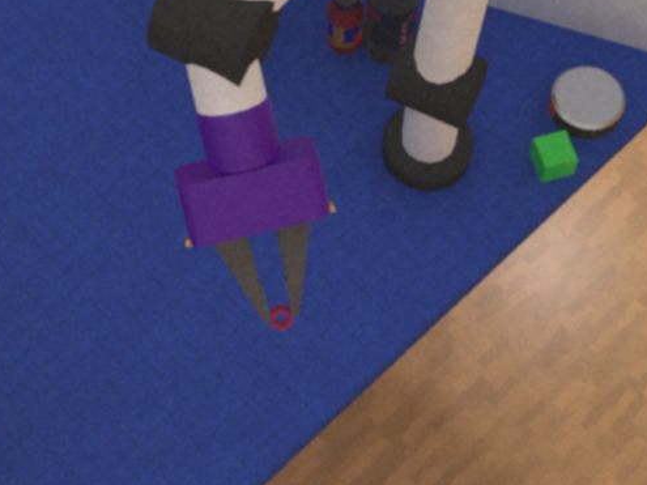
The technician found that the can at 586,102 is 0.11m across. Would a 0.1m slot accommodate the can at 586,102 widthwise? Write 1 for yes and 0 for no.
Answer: 0
